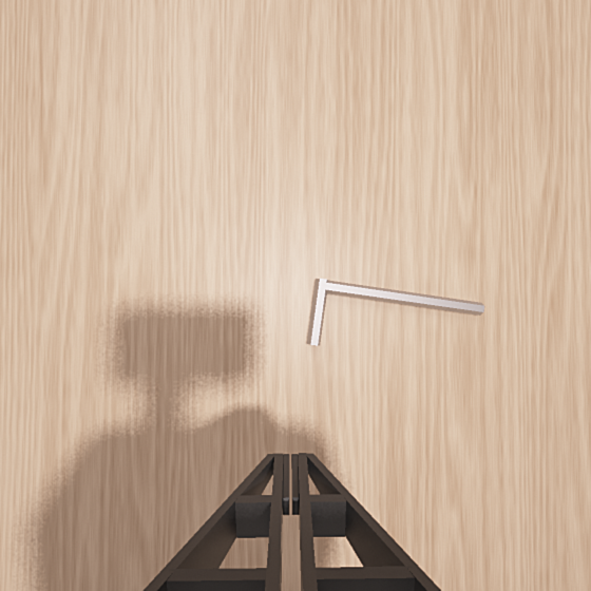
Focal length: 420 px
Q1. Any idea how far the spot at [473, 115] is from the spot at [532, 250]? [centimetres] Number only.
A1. 7.8

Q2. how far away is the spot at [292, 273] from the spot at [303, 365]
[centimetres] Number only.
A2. 4.6

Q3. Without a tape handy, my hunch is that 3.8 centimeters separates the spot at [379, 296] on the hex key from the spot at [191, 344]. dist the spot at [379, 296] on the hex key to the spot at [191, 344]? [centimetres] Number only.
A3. 9.6

